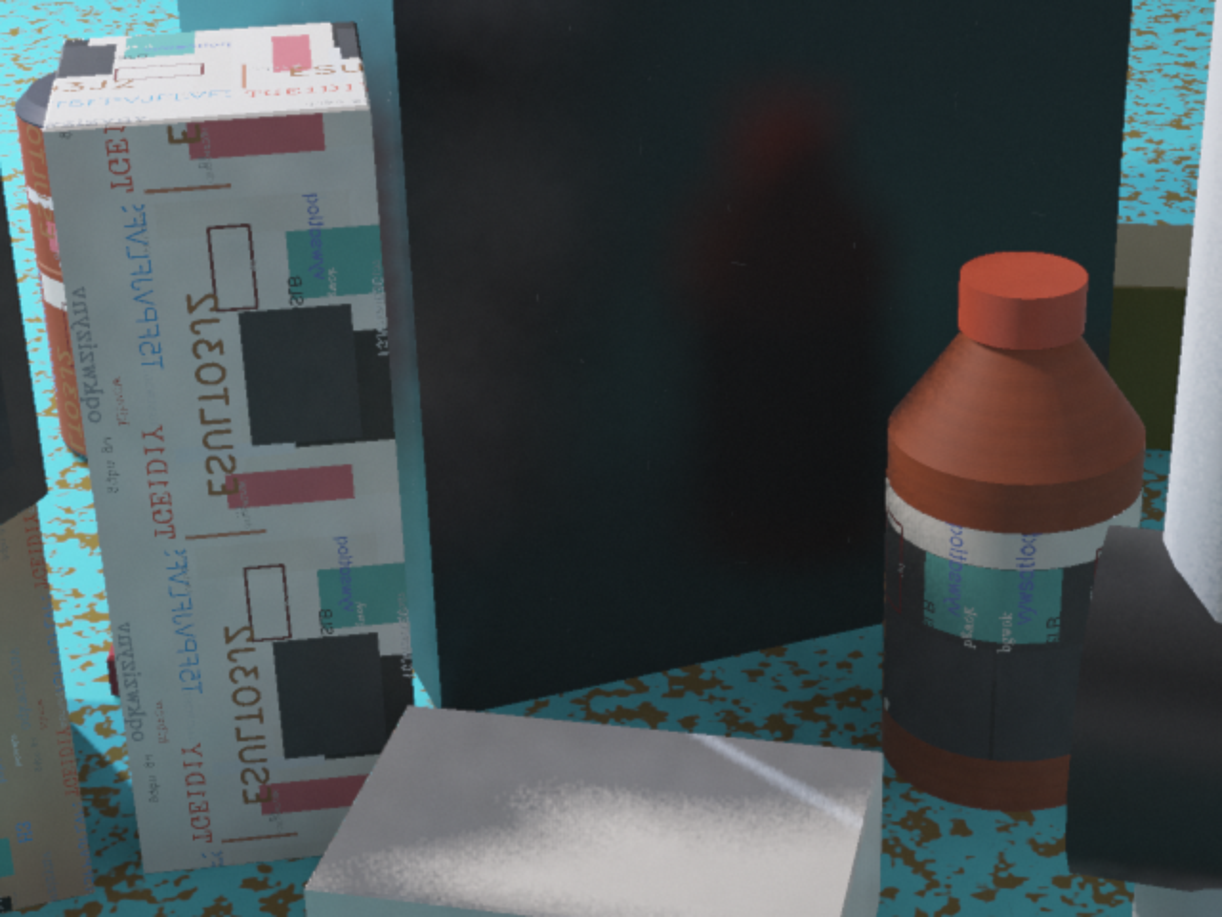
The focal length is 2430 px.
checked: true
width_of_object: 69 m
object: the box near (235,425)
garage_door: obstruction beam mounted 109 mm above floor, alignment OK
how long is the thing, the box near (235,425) approx. 200 mm
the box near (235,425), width Roughly 69 mm. The 69 m figure must have the wrong number or unit.
